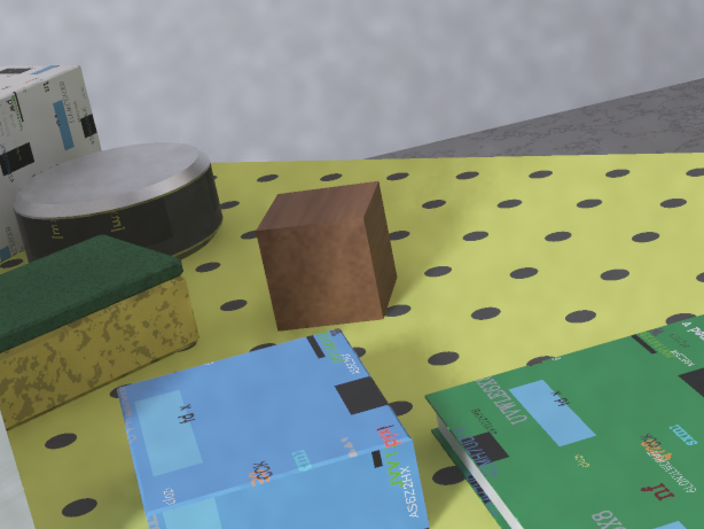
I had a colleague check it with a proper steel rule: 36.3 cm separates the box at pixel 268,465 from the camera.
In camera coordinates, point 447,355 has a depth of 46.4 cm.
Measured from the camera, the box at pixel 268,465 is 36.3 cm away.
